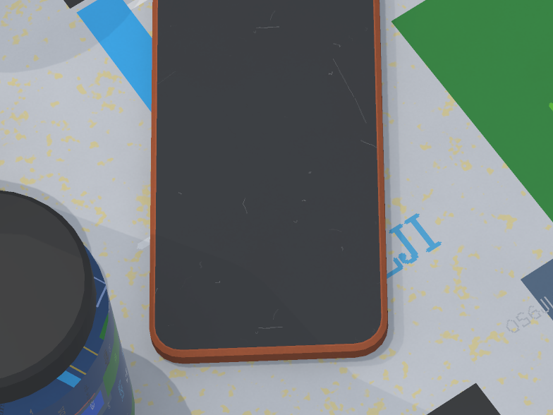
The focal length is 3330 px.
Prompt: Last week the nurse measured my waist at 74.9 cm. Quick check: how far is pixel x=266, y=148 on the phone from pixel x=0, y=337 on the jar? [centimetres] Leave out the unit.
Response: 16

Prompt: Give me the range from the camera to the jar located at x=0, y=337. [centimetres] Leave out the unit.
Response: 97.3

